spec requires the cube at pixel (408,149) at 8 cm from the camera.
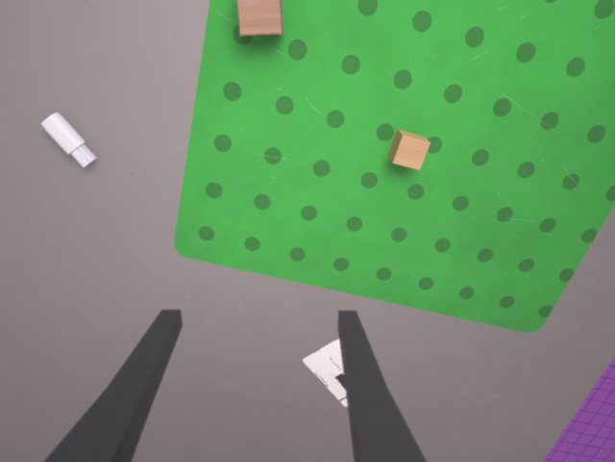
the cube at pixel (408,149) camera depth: 35.5 cm
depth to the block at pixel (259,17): 30.9 cm
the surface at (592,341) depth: 46.9 cm
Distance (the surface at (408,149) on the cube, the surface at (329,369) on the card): 25.9 cm
